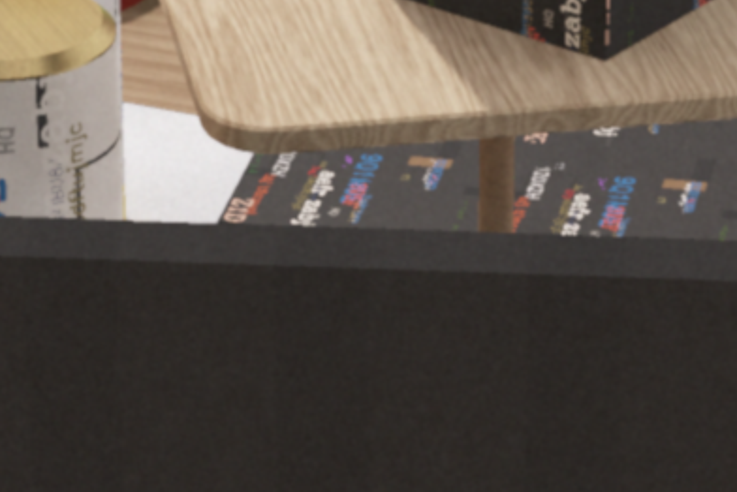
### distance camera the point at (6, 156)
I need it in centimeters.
120.5

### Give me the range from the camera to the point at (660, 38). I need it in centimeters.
112.1

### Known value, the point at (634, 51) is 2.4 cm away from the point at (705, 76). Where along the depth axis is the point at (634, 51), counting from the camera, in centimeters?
111.9

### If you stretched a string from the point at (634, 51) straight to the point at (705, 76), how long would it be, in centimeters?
2.4

